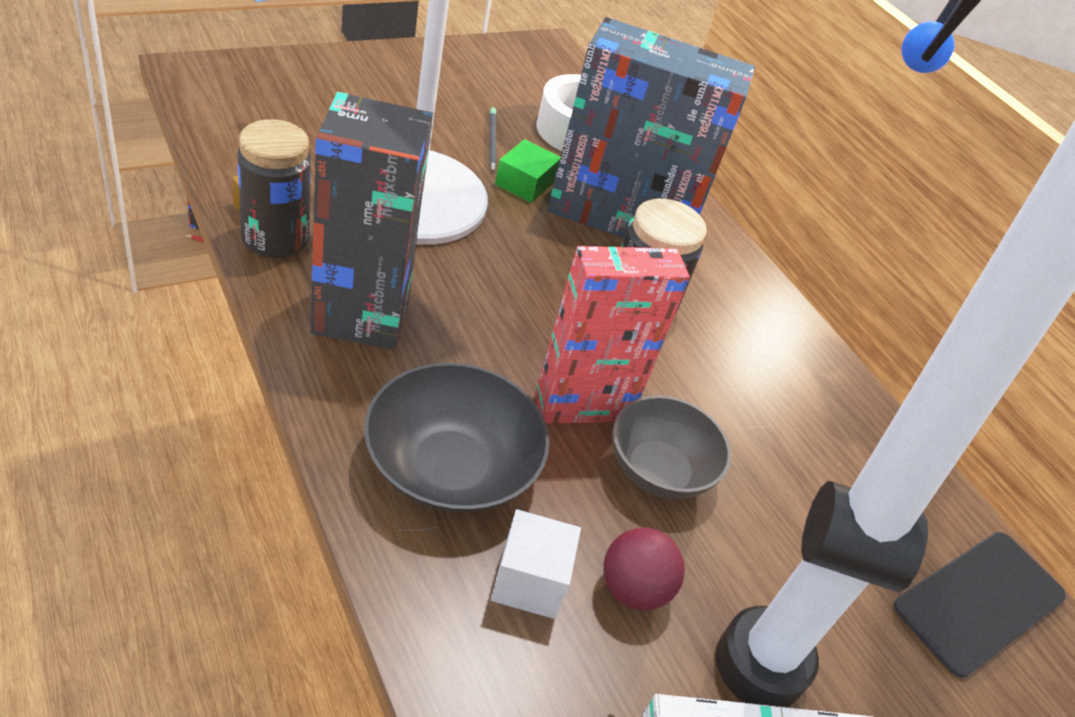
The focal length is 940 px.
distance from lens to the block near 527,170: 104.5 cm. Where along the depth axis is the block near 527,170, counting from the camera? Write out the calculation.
Distance = 104.5 cm (as stated)
Answer: 104.5 cm
